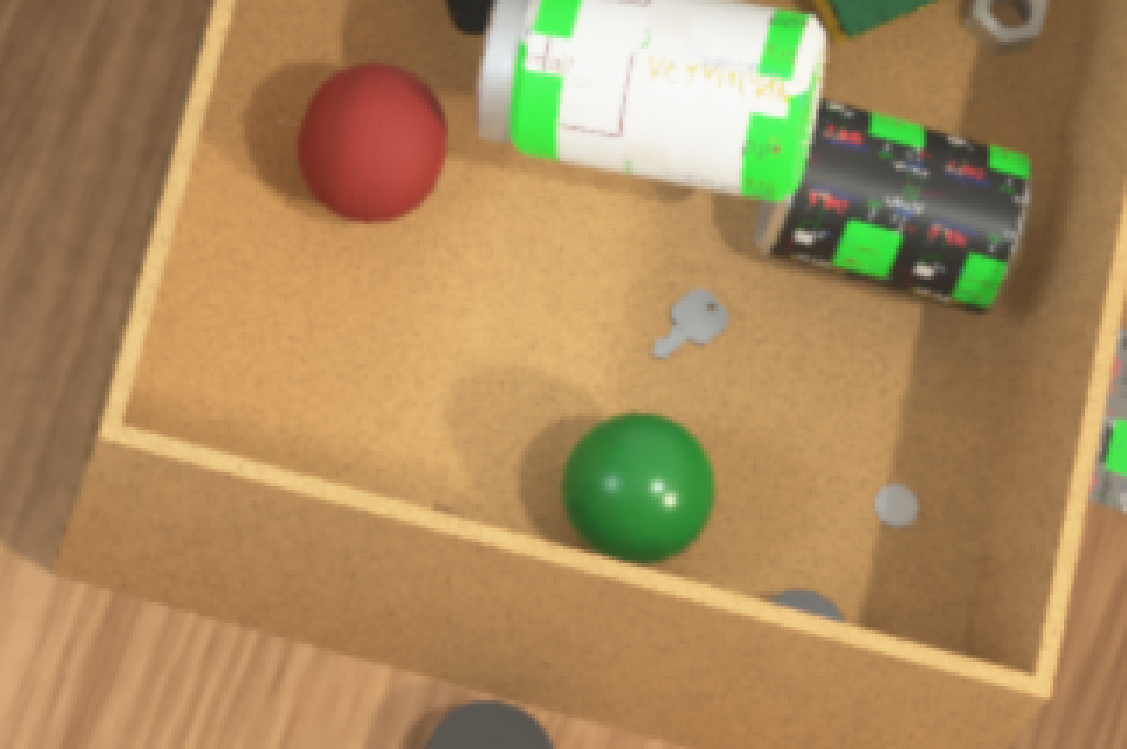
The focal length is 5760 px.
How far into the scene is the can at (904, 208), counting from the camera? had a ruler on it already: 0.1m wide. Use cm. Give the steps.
Real size ≈ 10.0 cm (as stated)
Endpoints: (803, 179), (1022, 241)
Apparent size = √((1022 − 803)² + (241 − 179)²) = 228 px
Depth = focal length × real size / apparent size = 5760 × 10.0 / 228 = 252.6 cm
